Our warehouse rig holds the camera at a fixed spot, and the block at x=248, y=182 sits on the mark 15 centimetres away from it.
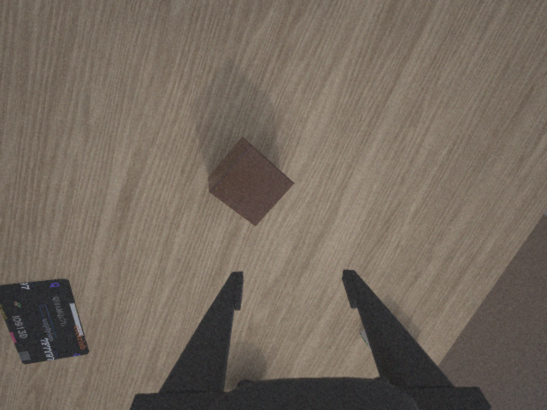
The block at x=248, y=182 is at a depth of 15 centimetres.
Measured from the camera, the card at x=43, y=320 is 19 centimetres away.
